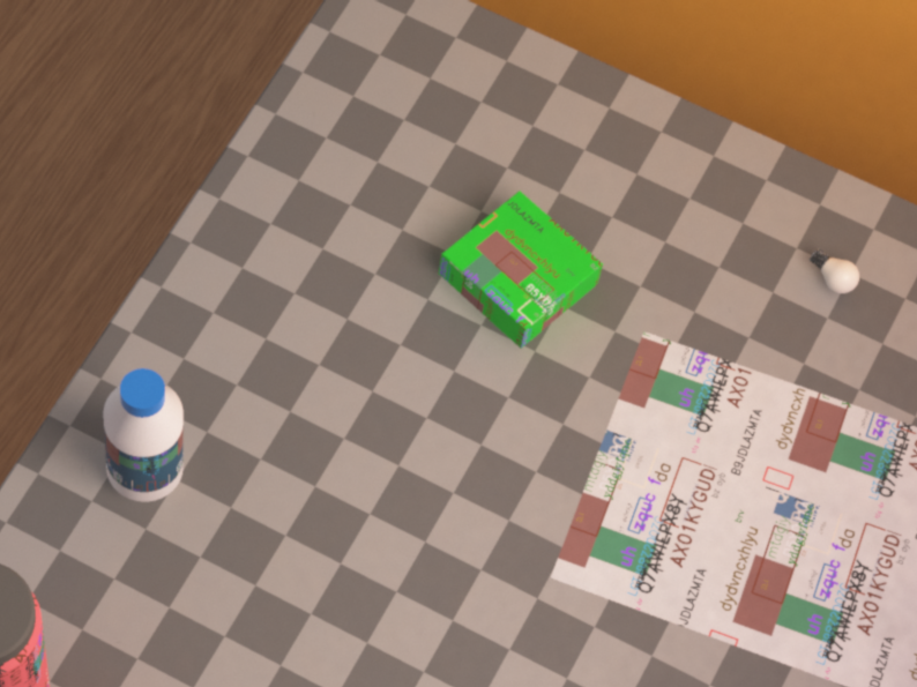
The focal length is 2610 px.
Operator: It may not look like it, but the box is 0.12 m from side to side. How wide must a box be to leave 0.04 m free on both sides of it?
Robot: 0.2 m
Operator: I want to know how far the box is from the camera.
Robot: 2.52 m
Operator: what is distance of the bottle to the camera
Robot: 2.34 m
